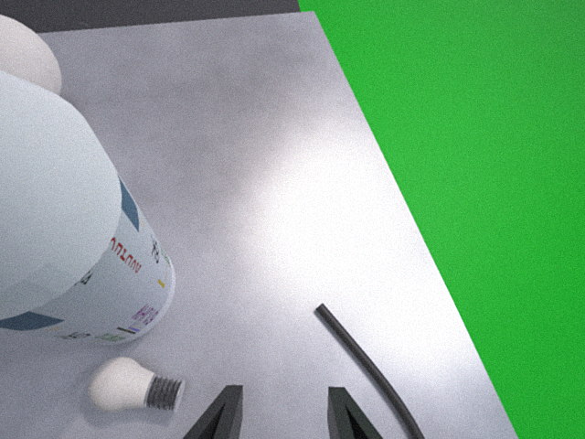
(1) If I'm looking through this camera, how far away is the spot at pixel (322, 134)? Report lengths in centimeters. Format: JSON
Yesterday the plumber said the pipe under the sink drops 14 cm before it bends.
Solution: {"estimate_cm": 29}
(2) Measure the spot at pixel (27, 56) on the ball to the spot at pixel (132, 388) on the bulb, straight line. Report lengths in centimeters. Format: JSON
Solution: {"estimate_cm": 20.7}
